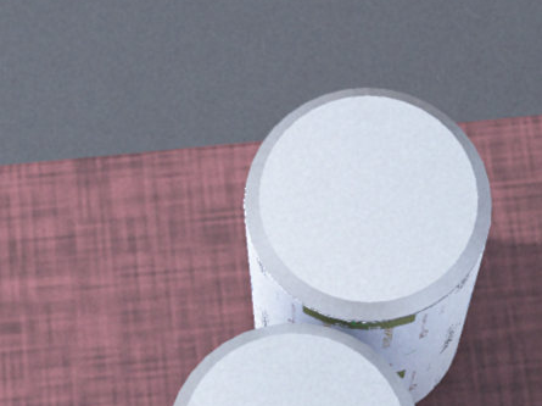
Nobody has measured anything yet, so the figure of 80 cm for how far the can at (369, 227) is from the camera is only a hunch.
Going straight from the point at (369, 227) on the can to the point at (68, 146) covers 97.8 cm.
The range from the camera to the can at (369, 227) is 51.4 cm.
